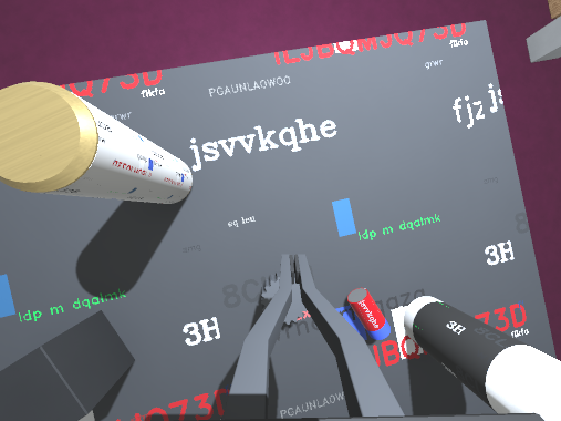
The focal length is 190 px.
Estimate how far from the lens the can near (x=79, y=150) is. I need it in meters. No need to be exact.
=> Approx. 0.09 meters.
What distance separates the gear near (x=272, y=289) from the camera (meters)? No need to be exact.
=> Approx. 0.21 meters.
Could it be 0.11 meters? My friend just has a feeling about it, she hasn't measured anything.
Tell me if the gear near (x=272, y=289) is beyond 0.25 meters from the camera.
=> No.
